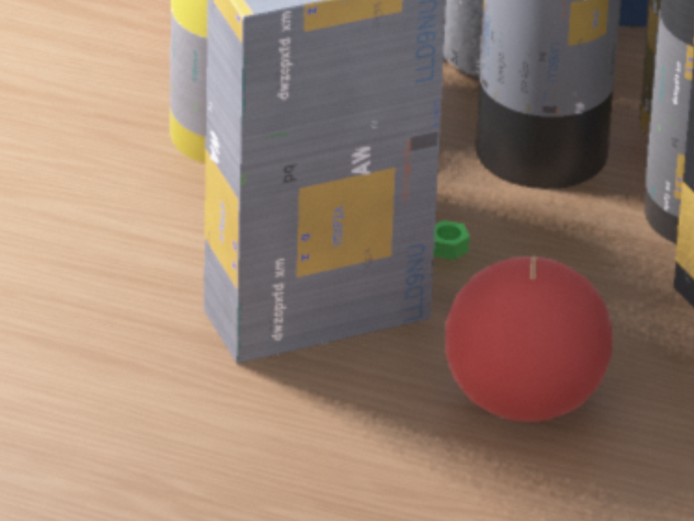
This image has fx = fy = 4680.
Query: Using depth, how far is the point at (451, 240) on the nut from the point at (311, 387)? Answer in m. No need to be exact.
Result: 0.1 m
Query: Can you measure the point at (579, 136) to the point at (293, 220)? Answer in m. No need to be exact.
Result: 0.2 m
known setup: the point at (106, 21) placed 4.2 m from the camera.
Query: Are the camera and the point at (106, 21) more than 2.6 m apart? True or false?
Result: true
